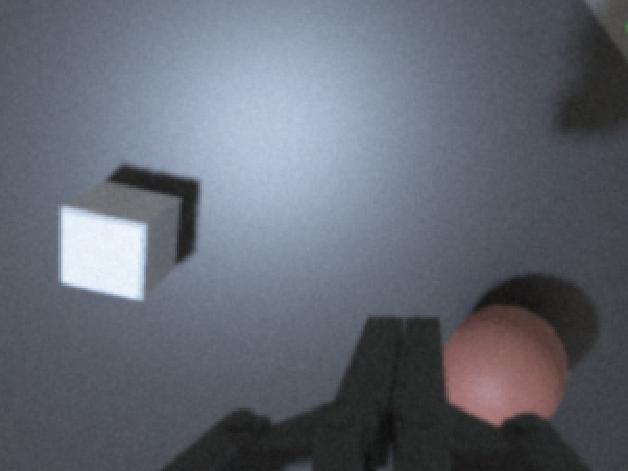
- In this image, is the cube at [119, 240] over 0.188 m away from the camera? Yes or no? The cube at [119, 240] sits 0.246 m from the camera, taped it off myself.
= Yes
